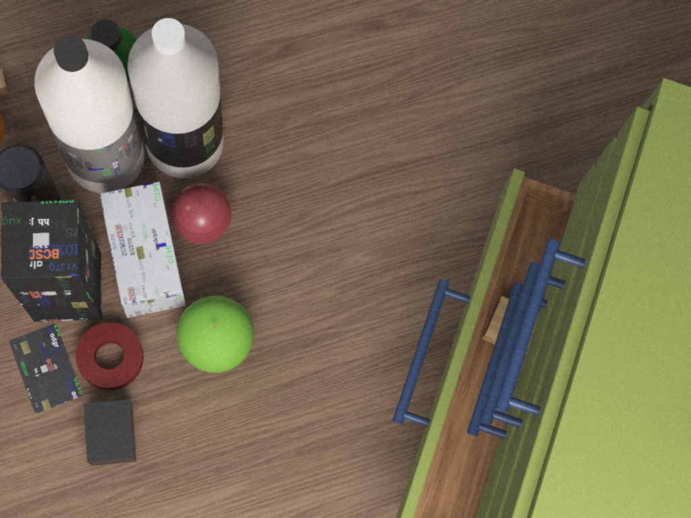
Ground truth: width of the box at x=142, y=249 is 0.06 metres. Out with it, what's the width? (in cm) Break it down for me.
Physical size = 6.0 cm (your figure)
So the width is 6.0 cm.
